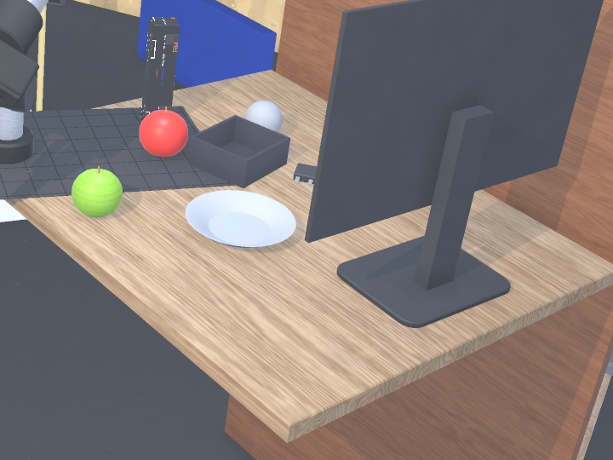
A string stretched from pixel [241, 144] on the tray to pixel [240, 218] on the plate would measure 0.25 meters.
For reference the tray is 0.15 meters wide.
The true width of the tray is 0.15 meters.
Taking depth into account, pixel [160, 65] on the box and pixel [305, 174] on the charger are 0.32 meters apart.
